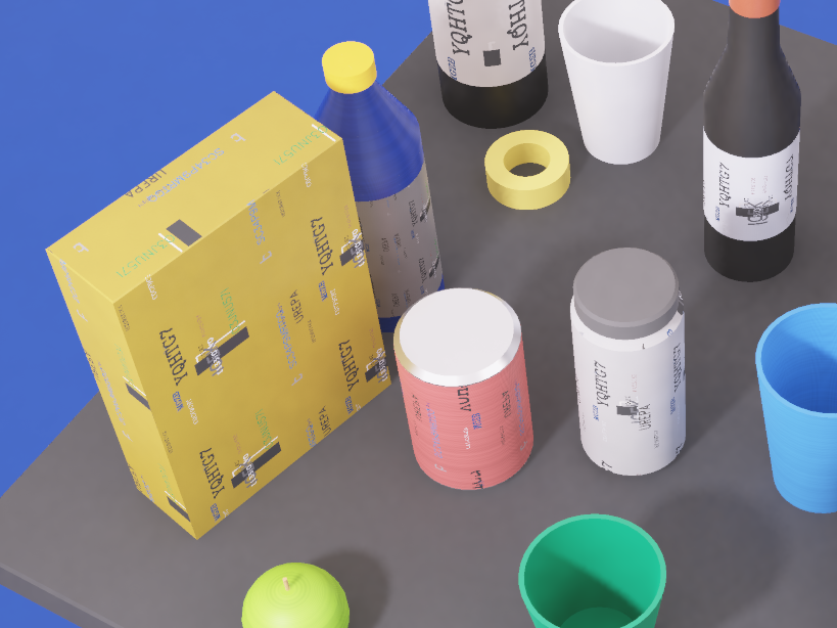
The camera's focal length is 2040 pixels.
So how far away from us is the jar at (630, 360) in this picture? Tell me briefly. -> 1152 mm, roughly.
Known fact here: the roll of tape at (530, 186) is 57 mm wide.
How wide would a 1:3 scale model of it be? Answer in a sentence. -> That would be 19 mm.
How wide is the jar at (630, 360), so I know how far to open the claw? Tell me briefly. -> 63 mm wide.
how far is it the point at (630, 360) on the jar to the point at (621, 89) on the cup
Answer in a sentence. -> It comes to 264 mm.
